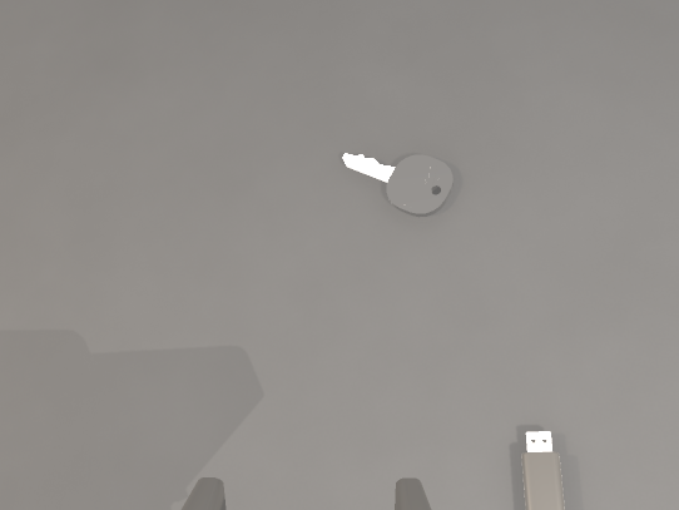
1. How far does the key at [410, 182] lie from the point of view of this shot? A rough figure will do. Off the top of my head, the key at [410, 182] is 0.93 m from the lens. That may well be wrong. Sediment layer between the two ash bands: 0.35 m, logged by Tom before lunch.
~0.27 m.
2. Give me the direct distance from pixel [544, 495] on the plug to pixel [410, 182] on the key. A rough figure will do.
~0.13 m.
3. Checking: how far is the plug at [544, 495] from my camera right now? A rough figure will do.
~0.21 m.
